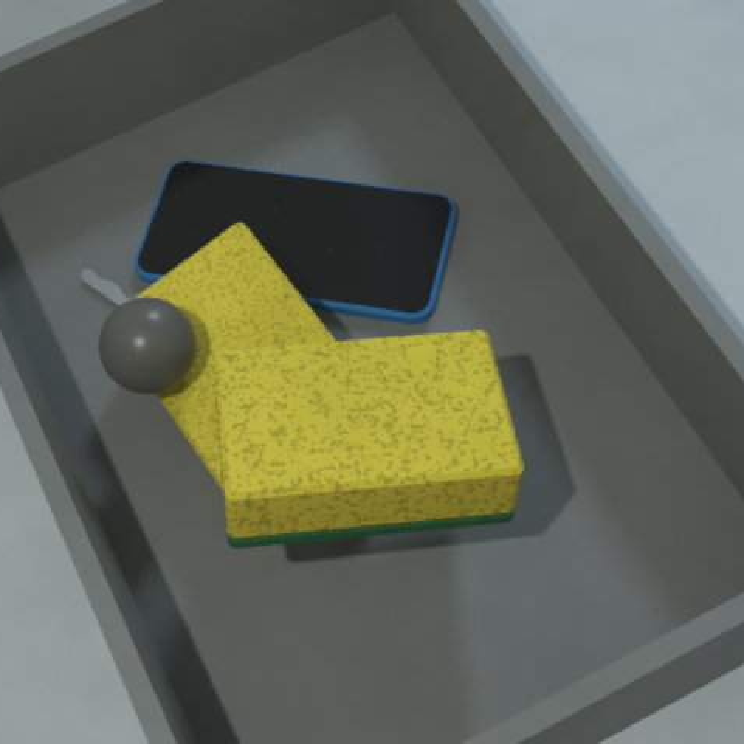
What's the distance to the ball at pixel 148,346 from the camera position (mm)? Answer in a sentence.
Measured from the camera, the ball at pixel 148,346 is 524 mm away.
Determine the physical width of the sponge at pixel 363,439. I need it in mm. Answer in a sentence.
Width-wise, the sponge at pixel 363,439 comes in at 75 mm.
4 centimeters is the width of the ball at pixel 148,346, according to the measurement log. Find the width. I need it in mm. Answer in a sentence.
The ball at pixel 148,346 has a width of 40 mm.
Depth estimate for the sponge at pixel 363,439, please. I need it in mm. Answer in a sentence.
The camera is separated from the sponge at pixel 363,439 by 505 mm.
